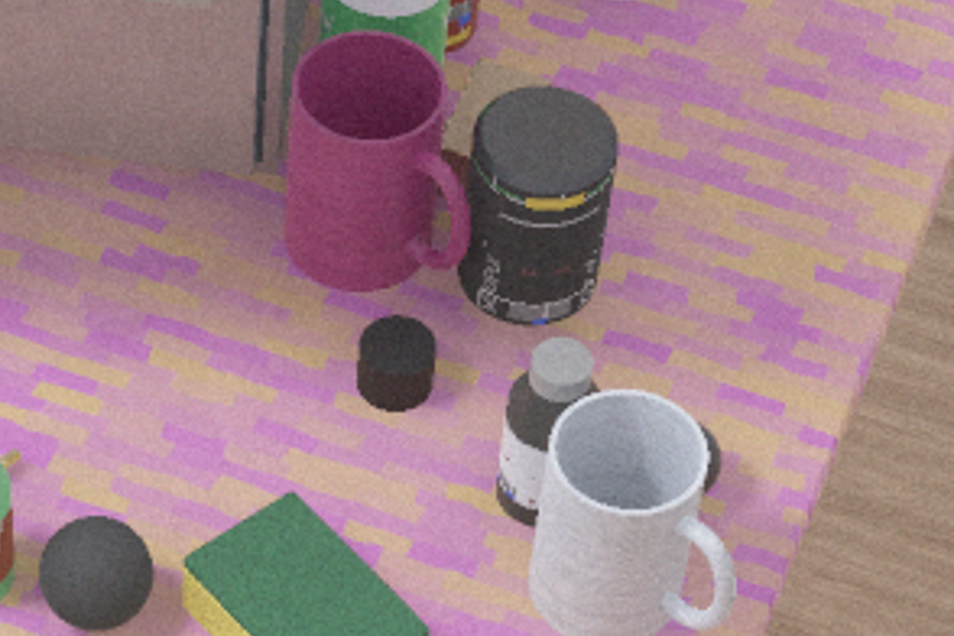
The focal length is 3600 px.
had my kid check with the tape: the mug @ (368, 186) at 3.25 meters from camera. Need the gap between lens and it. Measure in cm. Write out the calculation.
Depth = 325.0 cm (given)
Answer: 325.0 cm
